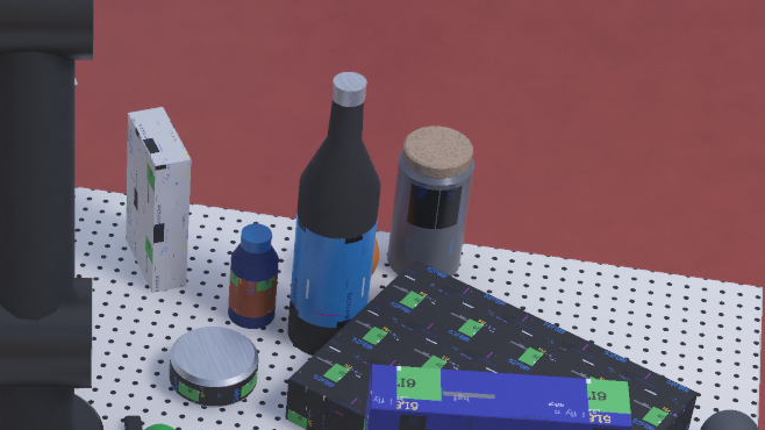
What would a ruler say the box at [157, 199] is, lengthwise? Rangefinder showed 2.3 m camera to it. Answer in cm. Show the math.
Depth ≈ 230.0 cm (given)
Edge pixels: (156, 291), (159, 107)
Size in pixels = √((159 - 156)² + (291 - 107)²) = 184 px
Focal length ≈ 2330 px
True size = depth · size in pixels / focal length = 230.0 · 184 / 2330 = 18.2 cm
